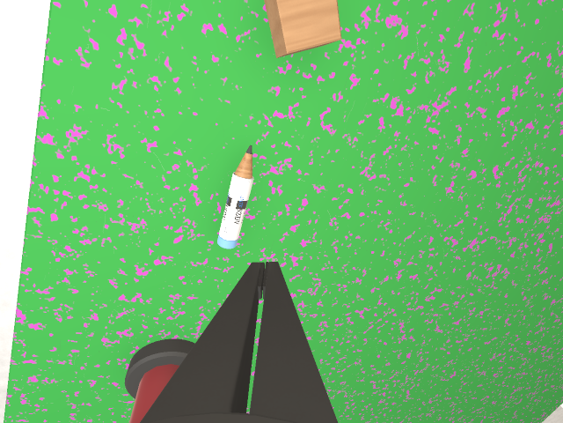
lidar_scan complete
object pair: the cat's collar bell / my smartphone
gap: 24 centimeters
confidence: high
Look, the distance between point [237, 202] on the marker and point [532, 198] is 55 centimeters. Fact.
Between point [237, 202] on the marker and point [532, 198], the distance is 55 centimeters.
